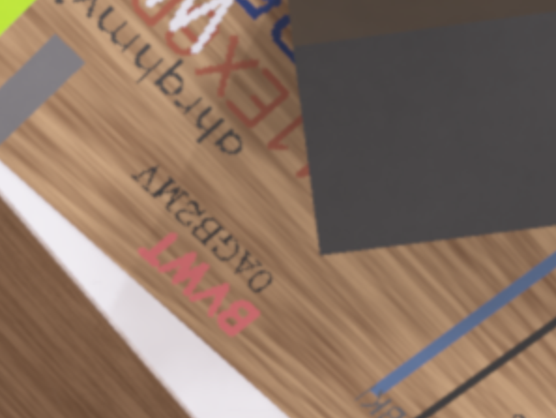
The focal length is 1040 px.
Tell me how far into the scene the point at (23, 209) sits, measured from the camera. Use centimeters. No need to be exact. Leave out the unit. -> 23
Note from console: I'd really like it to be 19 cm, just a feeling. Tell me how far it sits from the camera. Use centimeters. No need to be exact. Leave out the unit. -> 23
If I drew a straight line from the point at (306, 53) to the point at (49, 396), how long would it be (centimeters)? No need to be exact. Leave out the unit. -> 72
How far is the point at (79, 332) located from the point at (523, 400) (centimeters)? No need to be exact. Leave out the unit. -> 73
